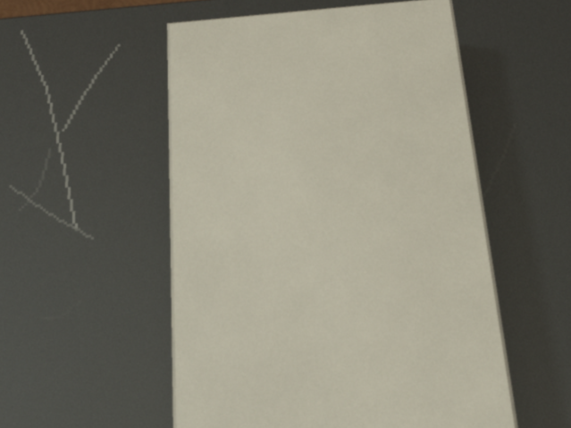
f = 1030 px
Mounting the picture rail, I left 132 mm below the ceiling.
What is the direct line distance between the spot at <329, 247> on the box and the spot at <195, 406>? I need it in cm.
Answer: Approximately 4.7 centimeters.
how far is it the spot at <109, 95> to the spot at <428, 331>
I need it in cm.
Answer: roughly 11.4 centimeters
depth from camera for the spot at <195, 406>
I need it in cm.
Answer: Roughly 22.3 centimeters from the viewpoint.
